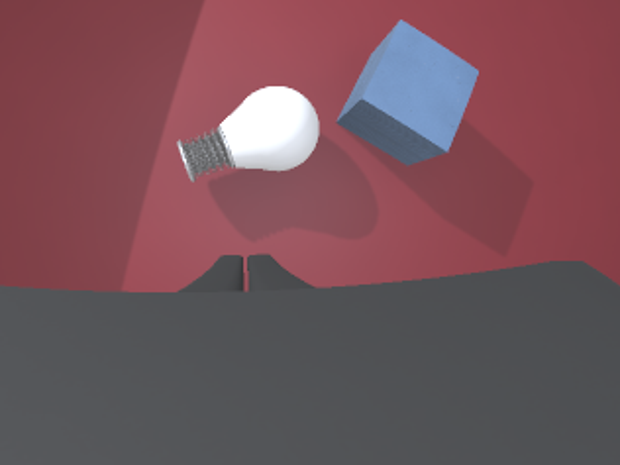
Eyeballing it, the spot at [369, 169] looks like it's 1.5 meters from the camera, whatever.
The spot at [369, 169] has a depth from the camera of 0.28 meters.
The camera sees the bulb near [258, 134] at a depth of 0.221 meters.
